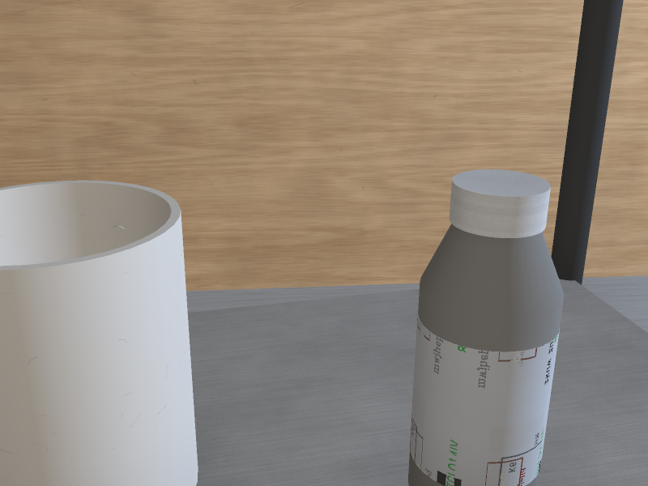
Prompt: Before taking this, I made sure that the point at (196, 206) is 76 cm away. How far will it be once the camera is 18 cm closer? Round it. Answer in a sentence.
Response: That comes to 58 cm.

